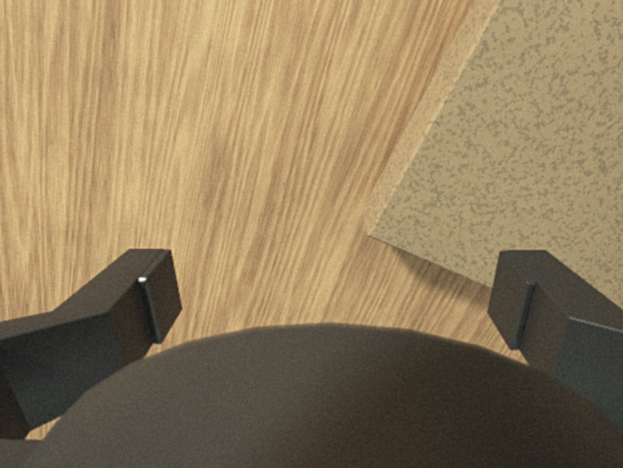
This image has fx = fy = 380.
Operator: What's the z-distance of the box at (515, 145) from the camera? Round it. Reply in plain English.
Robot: 11 centimeters from the camera.
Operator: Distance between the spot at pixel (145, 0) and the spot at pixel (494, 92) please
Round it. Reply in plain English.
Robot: They're about 11 centimeters apart.
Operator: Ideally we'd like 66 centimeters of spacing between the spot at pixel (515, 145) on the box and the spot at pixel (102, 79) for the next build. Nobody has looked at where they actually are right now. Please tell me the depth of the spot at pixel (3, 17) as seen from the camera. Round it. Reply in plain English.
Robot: Roughly 13 centimeters.
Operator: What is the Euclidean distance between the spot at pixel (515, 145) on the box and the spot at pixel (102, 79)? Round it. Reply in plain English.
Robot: They're about 14 centimeters apart.
